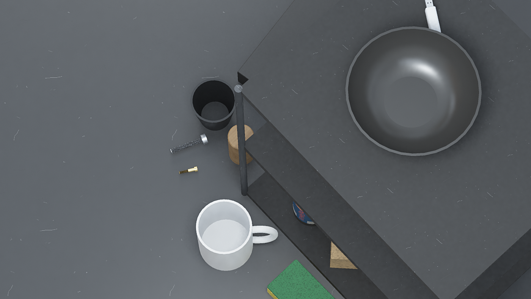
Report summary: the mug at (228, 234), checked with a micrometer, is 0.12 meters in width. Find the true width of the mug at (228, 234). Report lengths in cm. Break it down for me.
Actual span = 12.0 cm (your figure)
No estimate is needed, so the answer is 12.0 cm.
